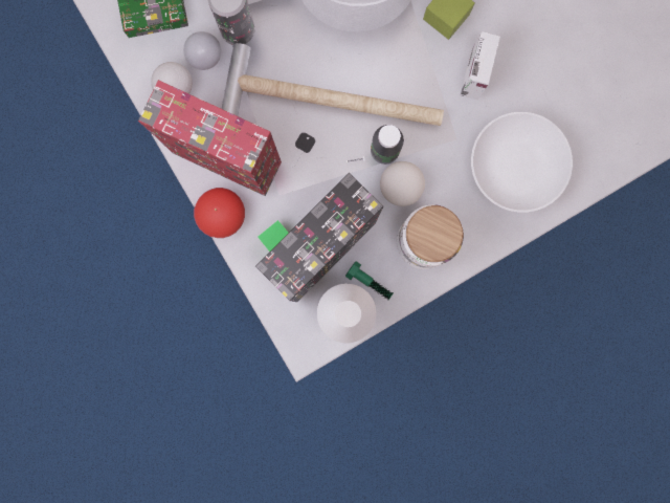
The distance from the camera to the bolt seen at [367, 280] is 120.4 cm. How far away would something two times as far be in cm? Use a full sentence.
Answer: That would be 240.8 centimeters.
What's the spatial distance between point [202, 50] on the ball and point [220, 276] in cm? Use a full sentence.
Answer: The 3D distance between point [202, 50] on the ball and point [220, 276] comes to 82 centimeters.
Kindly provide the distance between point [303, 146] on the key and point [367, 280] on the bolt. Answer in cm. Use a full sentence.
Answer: The vector from point [303, 146] on the key to point [367, 280] on the bolt has a length of 22.8 centimeters.
